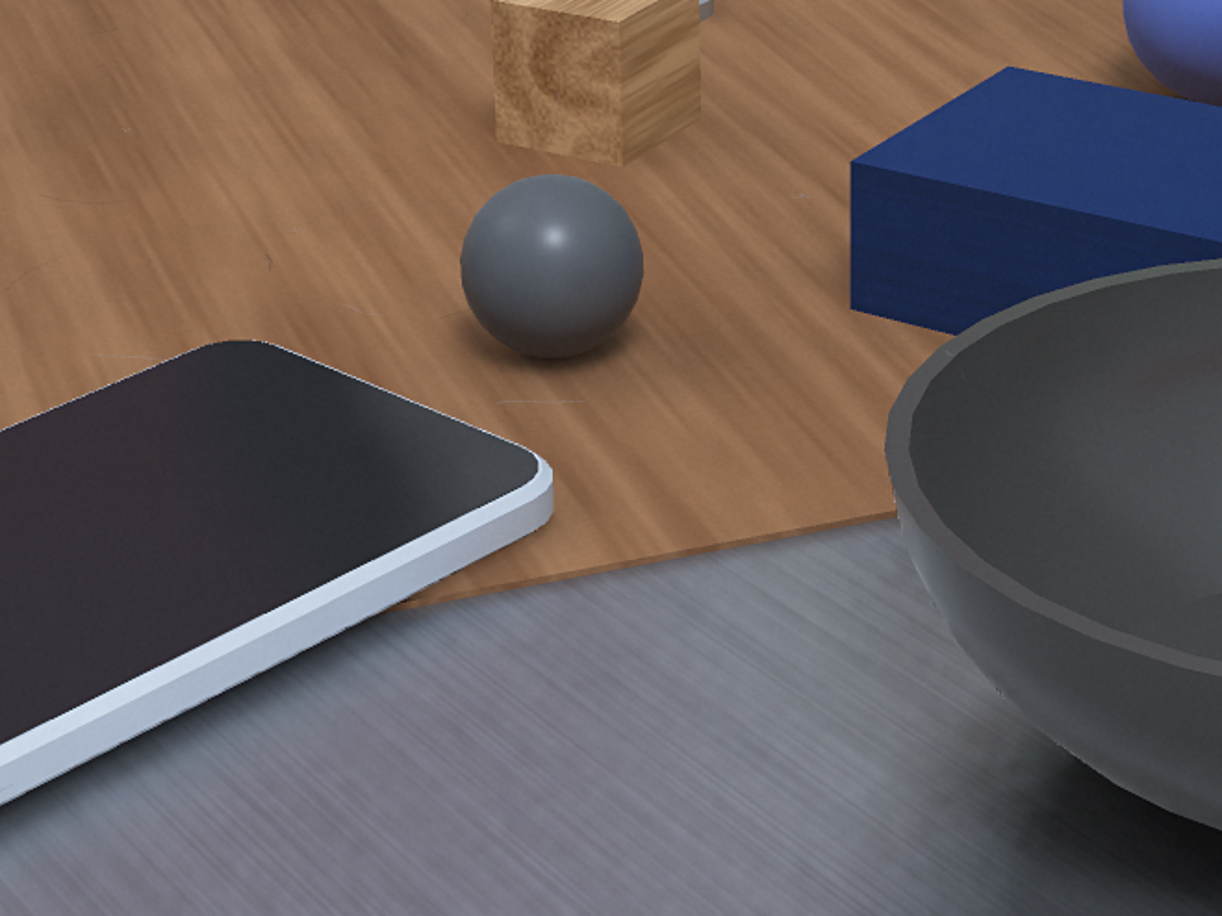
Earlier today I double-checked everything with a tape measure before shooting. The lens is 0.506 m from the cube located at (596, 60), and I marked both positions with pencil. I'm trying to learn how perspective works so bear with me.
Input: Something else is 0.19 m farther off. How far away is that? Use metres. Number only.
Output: 0.696
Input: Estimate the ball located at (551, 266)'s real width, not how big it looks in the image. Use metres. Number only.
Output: 0.025
